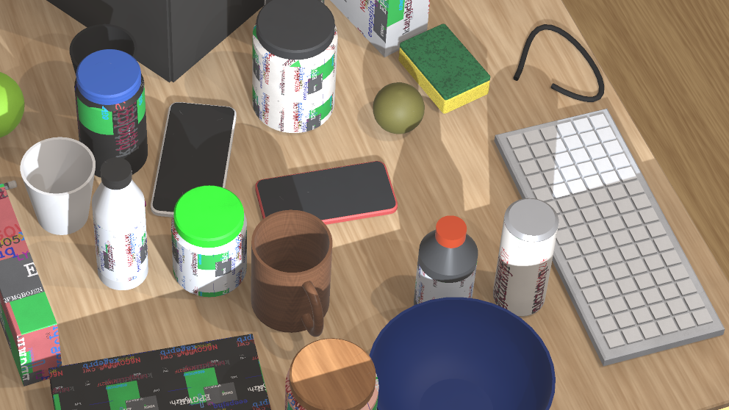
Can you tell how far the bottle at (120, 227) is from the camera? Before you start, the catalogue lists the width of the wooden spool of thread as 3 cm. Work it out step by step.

Actual size ≈ 5.1 cm
Opposite edges: (93, 225), (145, 221)
Size in pixels = sqrt((145 - 93)^2 + (225 - 221)^2) = 52 px
Focal length ≈ 2190 px
Distance from the camera = focal length * actual size / size in pixels = 2190 * 5.1 / 52 = 214.8 cm
